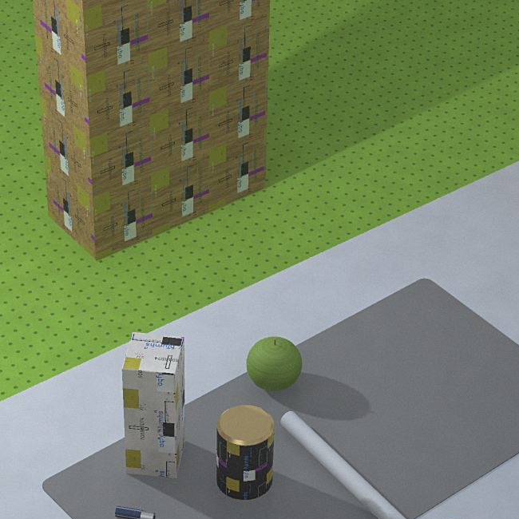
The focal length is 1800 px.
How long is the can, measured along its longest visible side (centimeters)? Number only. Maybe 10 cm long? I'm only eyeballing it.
13

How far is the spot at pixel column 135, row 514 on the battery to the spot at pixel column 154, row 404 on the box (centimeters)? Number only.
15

